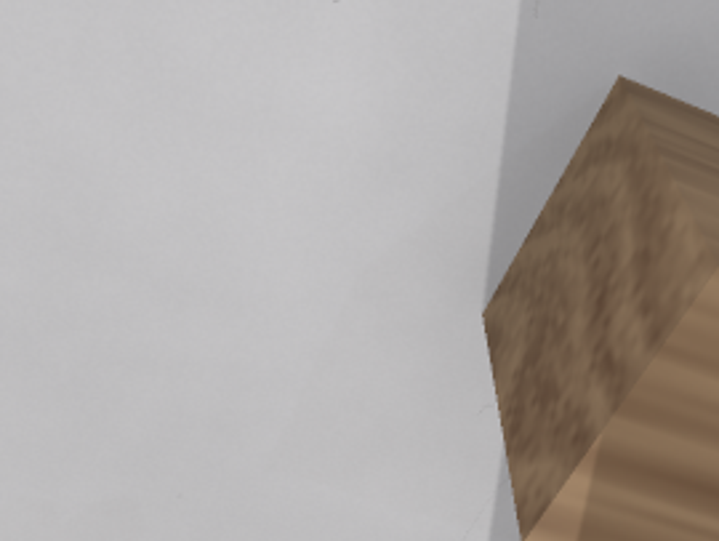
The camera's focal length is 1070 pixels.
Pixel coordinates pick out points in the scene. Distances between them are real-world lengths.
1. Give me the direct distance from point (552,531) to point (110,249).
That's roughly 8 cm.
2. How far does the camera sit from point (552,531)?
12.9 cm from the camera.
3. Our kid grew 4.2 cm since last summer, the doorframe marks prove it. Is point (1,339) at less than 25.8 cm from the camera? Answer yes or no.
Yes
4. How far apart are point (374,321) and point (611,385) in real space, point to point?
It's about 5.8 cm.
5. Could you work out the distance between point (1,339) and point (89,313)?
Somewhere around 1.6 cm.
